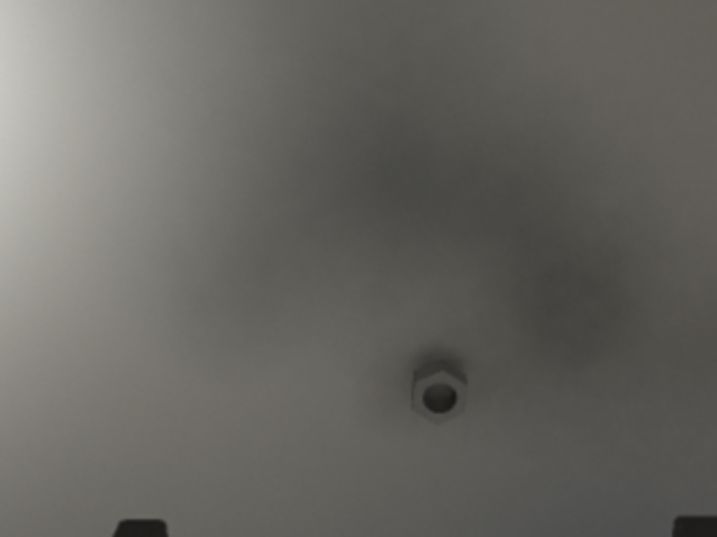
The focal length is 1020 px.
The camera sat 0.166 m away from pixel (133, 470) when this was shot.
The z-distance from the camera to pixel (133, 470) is 0.166 m.
